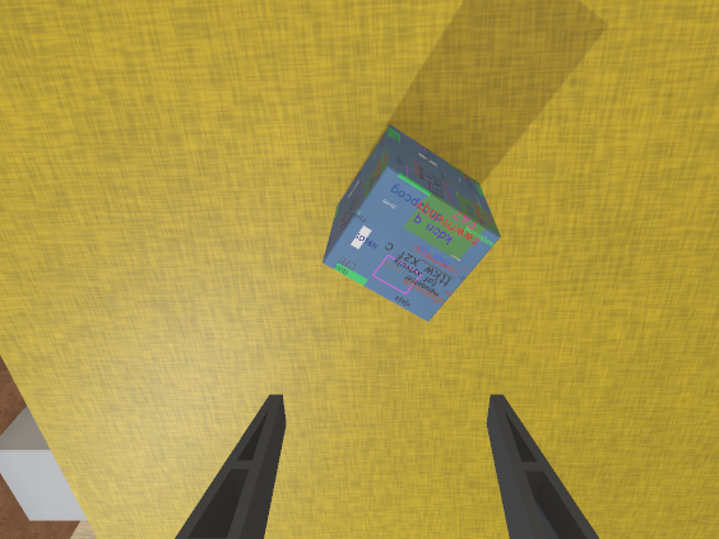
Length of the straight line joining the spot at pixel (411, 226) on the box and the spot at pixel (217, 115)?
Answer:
14.6 centimetres
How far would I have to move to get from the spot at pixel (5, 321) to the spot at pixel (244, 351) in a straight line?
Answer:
18.4 centimetres
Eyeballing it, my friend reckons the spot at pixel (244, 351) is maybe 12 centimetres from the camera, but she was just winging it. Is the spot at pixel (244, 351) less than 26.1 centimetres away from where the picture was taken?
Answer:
no
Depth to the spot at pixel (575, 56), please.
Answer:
28.4 centimetres
